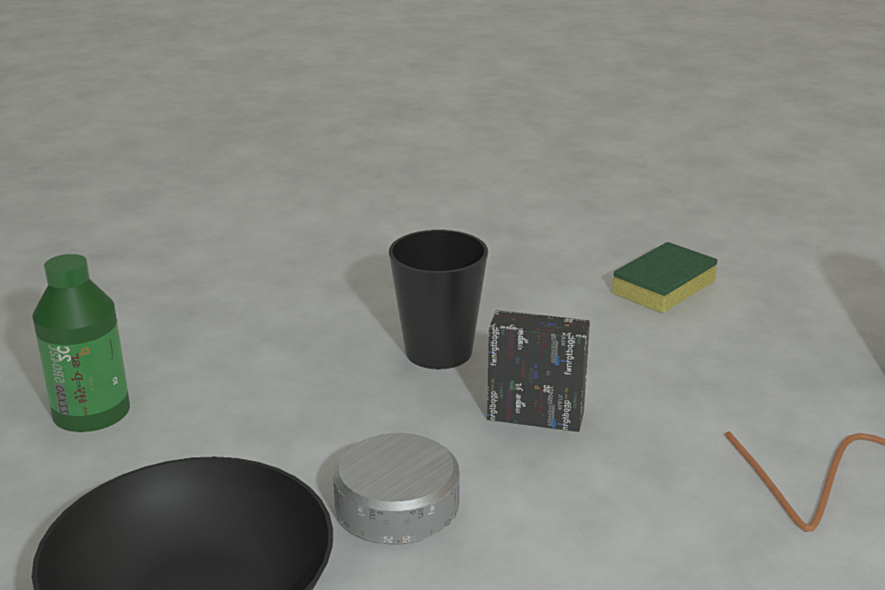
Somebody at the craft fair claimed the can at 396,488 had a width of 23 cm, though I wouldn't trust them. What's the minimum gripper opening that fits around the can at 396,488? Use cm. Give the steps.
Depth ≈ 75.3 cm
Edge pixels: (333, 492), (459, 484)
Apparent span = √((459 - 333)² + (492 - 484)²) = 126 px
Focal length ≈ 1140 px
Real span = depth · apparent span / focal length = 75.3 · 126 / 1140 = 8.3 cm
